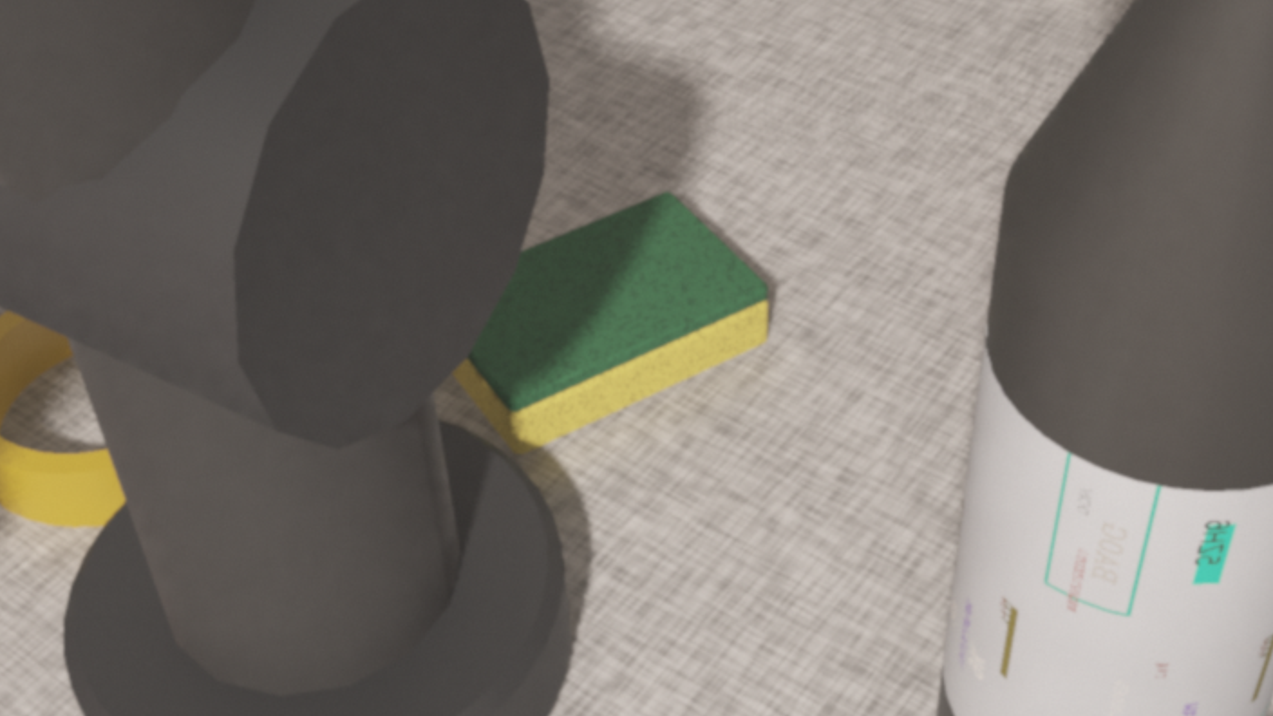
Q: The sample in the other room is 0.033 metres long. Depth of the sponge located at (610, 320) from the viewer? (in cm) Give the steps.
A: Actual size ≈ 9.9 cm
Edges: (460, 381), (734, 254)
Size in pixels = √((734 - 460)² + (381 - 254)²) = 302 px
Focal length ≈ 1720 px
Depth = focal length · actual size / size in pixels = 1720 · 9.9 / 302 = 56.4 cm
